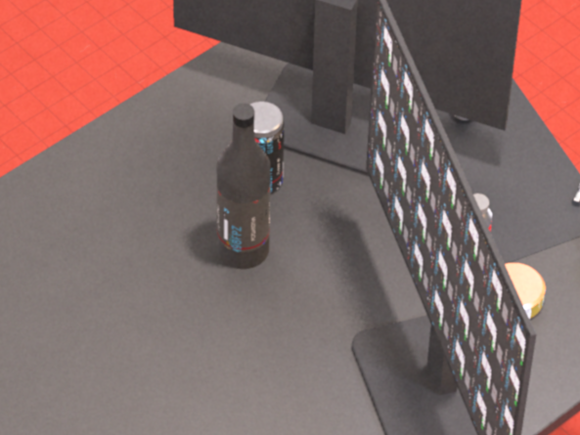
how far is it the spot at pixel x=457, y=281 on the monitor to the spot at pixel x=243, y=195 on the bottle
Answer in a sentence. A string stretched from the spot at pixel x=457, y=281 on the monitor to the spot at pixel x=243, y=195 on the bottle would measure 0.41 m.
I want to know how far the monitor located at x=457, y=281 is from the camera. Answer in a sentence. Along the camera's viewing axis, the monitor located at x=457, y=281 is 3.29 m out.
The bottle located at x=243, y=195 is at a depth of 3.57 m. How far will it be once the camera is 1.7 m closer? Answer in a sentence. Going by the figure you gave, it's 1.87 m.
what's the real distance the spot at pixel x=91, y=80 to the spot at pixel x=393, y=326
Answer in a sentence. The direct distance between the spot at pixel x=91, y=80 and the spot at pixel x=393, y=326 works out to 1.45 m.
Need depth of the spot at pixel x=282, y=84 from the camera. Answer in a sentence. The spot at pixel x=282, y=84 sits 3.91 m from the camera.
